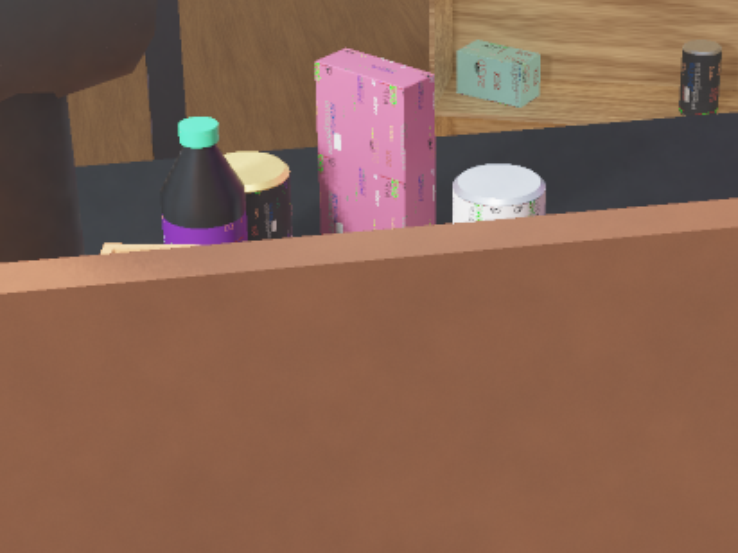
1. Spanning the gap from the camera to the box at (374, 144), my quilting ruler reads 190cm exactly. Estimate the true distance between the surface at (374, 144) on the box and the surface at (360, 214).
~8.5cm
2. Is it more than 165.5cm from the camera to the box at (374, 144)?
yes
